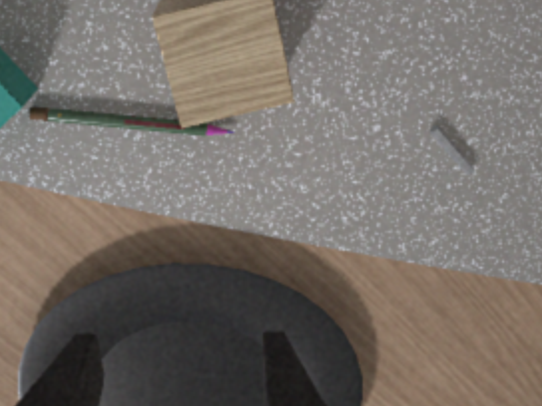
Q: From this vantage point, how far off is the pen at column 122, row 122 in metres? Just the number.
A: 0.332
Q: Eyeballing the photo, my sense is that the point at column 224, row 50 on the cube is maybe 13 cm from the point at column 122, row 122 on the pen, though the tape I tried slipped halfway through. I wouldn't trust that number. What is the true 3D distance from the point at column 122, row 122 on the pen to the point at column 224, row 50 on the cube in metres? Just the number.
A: 0.083
